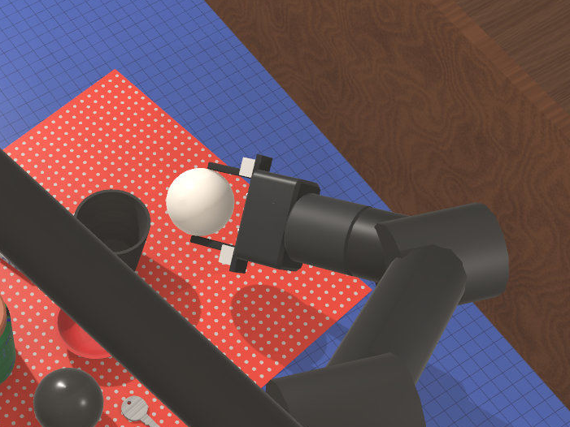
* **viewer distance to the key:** 1229 millimetres
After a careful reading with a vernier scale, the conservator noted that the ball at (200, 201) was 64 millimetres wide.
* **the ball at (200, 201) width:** 64 millimetres
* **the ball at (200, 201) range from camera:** 1195 millimetres
